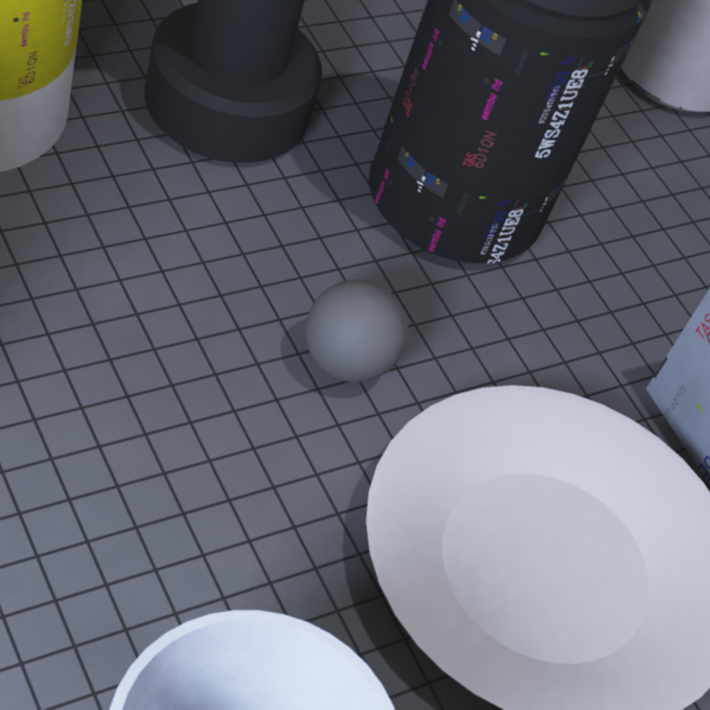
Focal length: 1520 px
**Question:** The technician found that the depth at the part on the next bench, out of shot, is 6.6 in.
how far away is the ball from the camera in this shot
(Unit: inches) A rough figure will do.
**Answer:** 22

